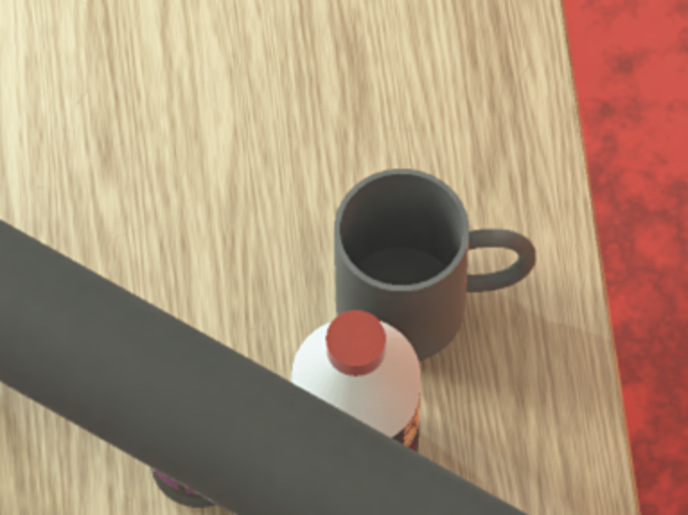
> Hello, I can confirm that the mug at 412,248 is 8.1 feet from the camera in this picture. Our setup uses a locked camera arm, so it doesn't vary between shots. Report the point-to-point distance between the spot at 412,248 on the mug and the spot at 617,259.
Measured point to point, the spot at 412,248 on the mug and the spot at 617,259 are 3.6 feet apart.
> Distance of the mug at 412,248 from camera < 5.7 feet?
Nope.
